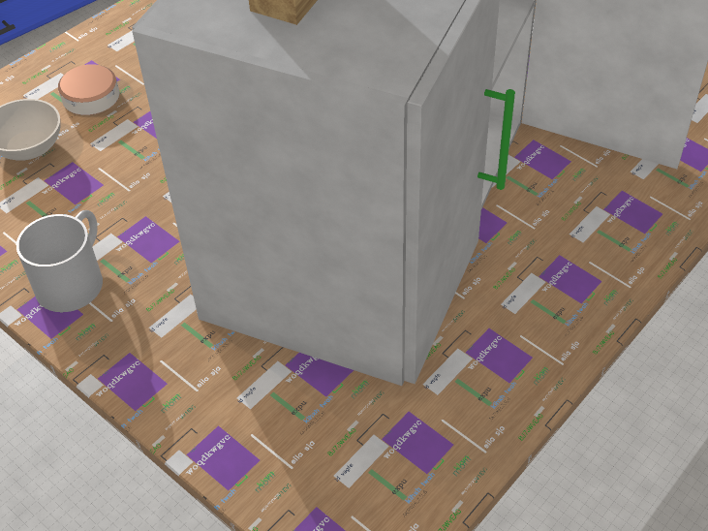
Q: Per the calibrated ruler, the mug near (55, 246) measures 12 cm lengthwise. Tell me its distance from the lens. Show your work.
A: True size ≈ 12.0 cm (from the question)
Endpoints: (54, 214), (66, 311)
Apparent size = √((66 - 54)² + (311 - 214)²) = 98 px
Focal length ≈ 1060 px
Depth = focal length · true size / apparent size = 1060 · 12.0 / 98 = 129.8 cm
